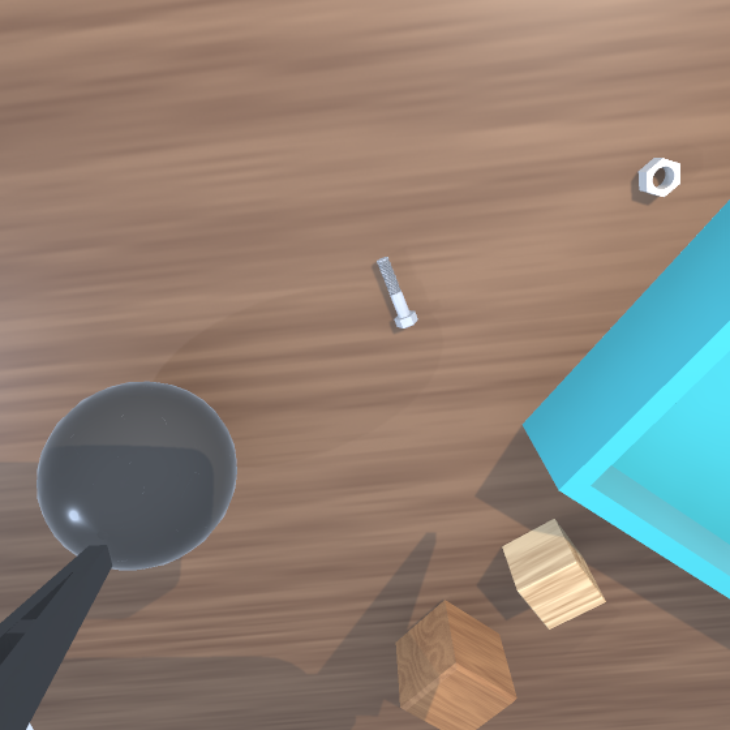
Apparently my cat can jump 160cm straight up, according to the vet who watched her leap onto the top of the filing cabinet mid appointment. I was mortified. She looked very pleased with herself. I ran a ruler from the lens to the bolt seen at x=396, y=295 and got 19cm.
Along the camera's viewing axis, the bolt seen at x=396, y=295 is 19cm out.
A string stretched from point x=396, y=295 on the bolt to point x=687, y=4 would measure 12cm.
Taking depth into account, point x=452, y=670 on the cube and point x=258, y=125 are 22cm apart.
